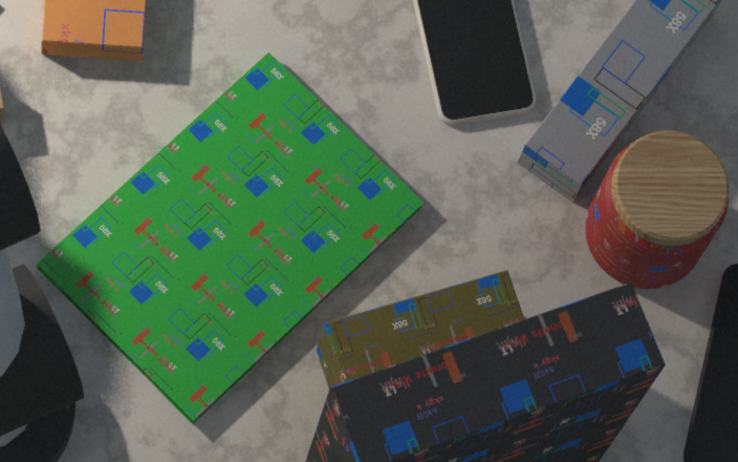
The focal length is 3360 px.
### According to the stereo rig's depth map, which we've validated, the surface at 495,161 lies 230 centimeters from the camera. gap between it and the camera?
230 centimeters

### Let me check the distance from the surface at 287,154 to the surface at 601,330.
38 centimeters

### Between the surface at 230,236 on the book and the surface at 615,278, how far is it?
26 centimeters

